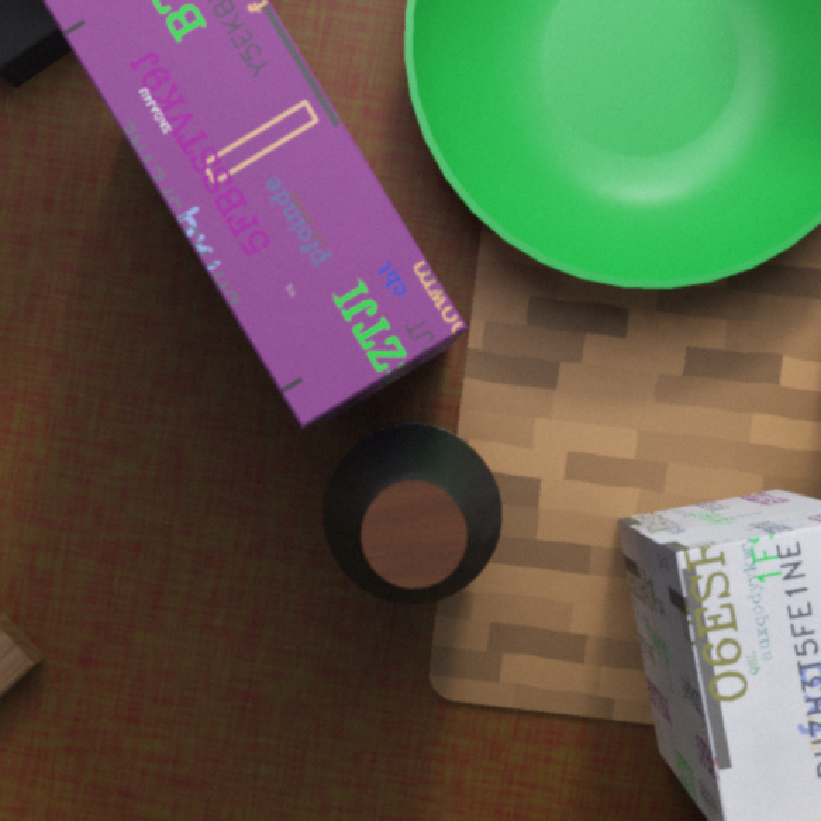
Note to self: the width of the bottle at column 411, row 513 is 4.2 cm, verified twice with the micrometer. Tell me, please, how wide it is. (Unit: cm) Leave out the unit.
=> 4.2
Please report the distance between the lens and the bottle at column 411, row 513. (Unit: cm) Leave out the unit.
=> 37.9
